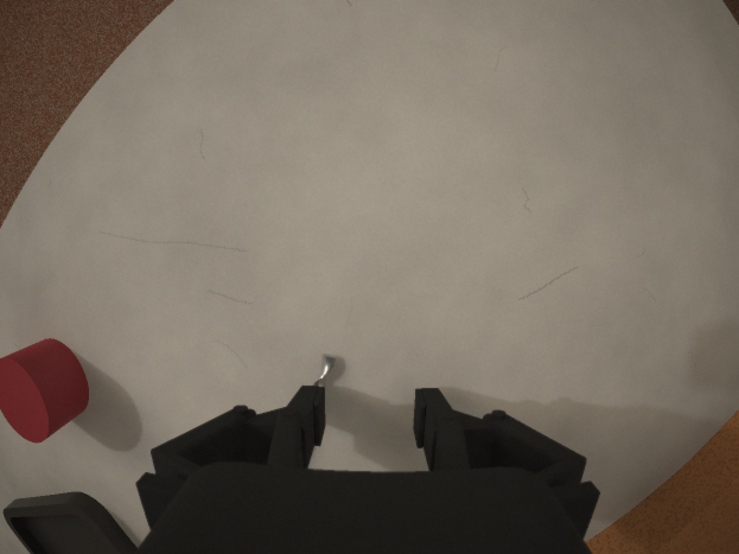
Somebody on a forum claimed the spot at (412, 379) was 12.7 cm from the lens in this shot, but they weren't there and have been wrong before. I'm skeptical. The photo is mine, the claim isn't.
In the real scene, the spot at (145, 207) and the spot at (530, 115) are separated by 15.1 cm, point to point.
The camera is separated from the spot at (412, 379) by 14.3 cm.
